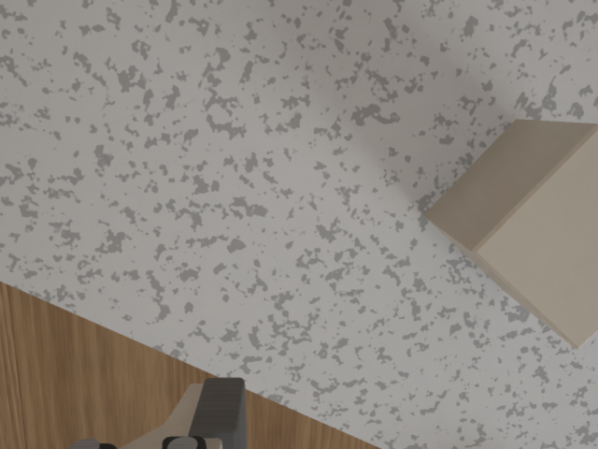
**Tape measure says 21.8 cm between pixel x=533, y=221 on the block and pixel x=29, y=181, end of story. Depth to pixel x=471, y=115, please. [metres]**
0.231

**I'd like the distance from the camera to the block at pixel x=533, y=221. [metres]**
0.18

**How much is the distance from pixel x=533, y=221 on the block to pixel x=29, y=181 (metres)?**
0.218

